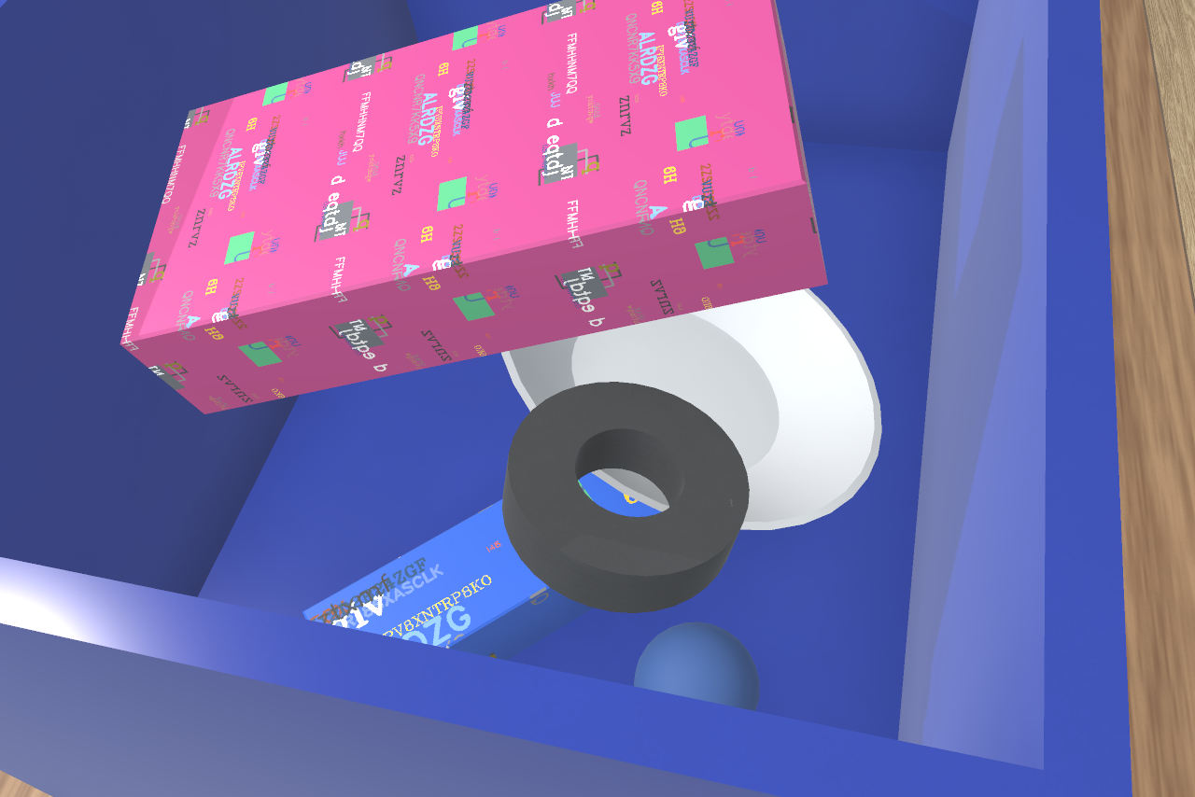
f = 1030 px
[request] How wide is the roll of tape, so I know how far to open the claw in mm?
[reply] Maybe 67 mm.
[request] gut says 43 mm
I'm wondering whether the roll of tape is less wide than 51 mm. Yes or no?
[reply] No
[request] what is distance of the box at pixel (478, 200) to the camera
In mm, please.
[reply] It's about 246 mm away.
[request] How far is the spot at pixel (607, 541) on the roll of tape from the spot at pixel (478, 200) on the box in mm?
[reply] The distance is about 97 mm.
